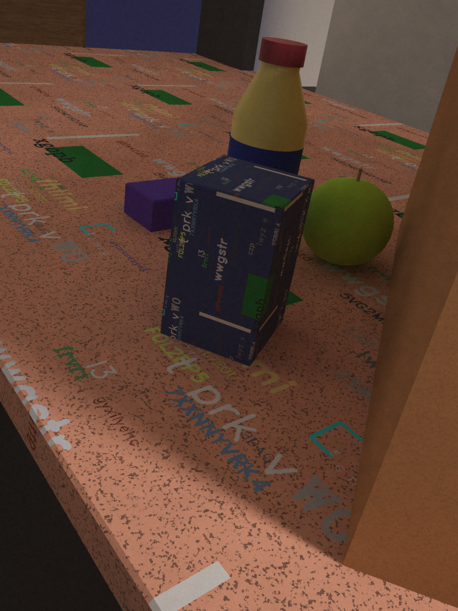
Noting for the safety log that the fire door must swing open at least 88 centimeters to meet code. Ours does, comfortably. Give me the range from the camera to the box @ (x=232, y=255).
Approx. 30 centimeters.
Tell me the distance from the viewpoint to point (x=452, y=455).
Approx. 19 centimeters.
